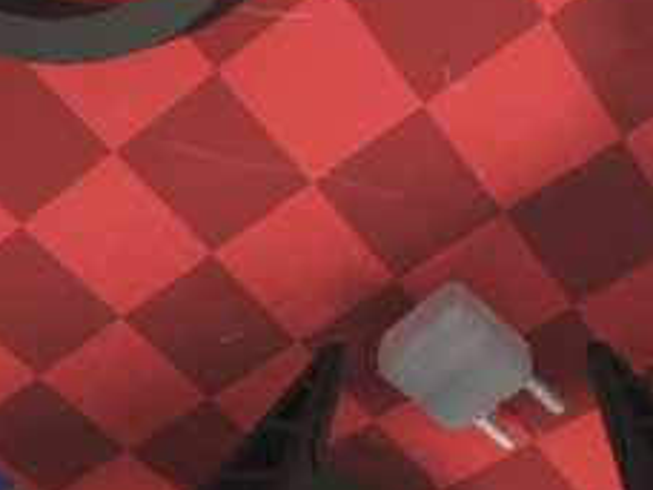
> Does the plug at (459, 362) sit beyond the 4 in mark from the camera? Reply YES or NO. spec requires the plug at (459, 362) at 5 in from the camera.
YES
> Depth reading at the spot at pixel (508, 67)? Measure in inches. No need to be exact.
About 5 in from the camera.
